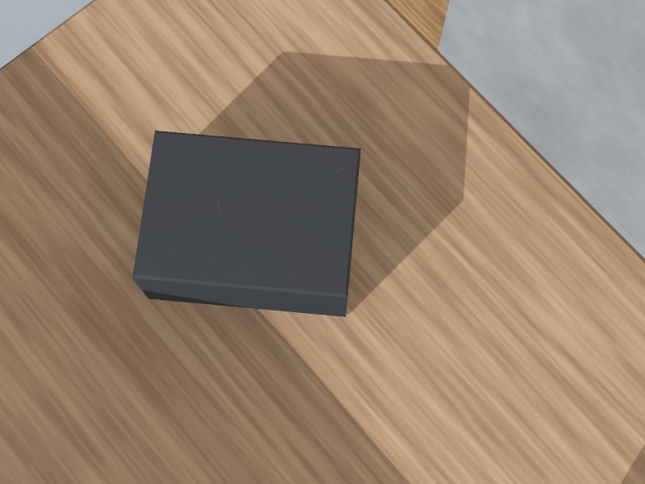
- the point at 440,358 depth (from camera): 311 mm
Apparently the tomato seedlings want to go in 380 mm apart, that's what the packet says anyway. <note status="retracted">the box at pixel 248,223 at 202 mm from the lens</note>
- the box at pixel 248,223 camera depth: 293 mm
